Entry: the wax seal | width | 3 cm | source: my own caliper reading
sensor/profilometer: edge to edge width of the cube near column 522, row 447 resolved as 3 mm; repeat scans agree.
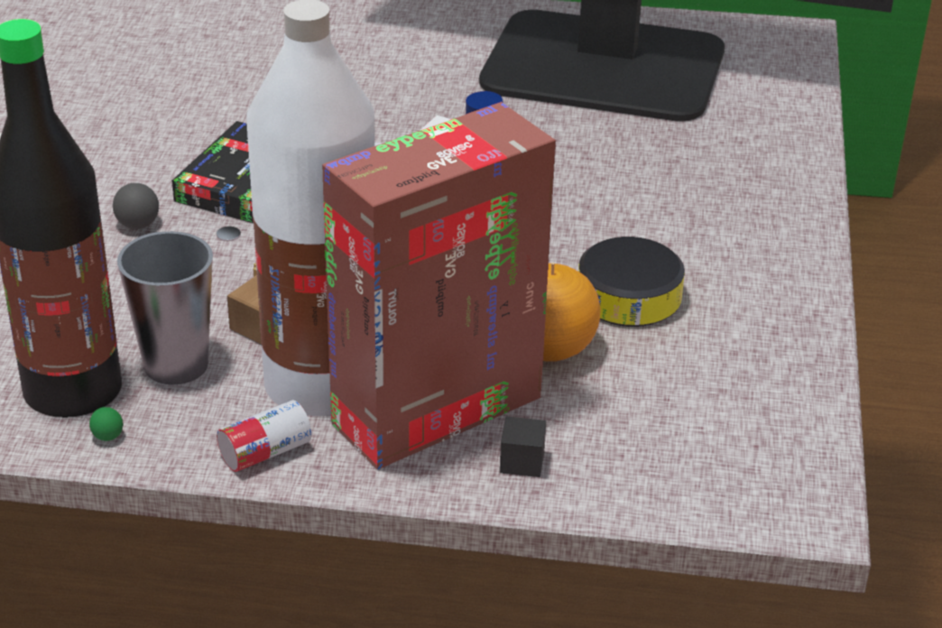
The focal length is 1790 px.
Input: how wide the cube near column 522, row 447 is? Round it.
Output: I think there's been a mix-up: it looks like 3 cm, not 3 mm.
